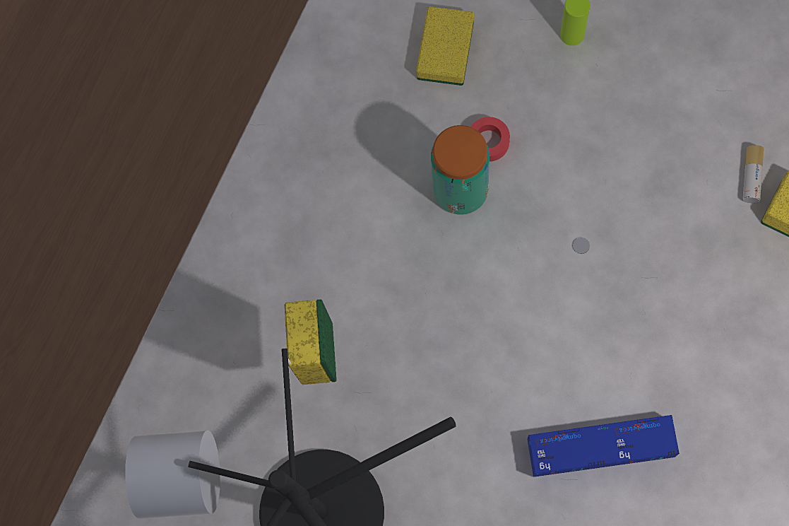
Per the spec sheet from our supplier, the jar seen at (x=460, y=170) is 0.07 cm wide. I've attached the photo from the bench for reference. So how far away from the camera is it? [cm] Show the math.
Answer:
0.07 cm can't be right, so I'll go by the picture.
True size ~ 6.6 cm
Endpoints: (431, 170), (488, 170)
Size in pixels = 488 - 431 = 57 px
Focal length ~ 1230 px
Depth = focal length * true size / size in pixels = 1230 * 6.6 / 57 = 142.4 cm
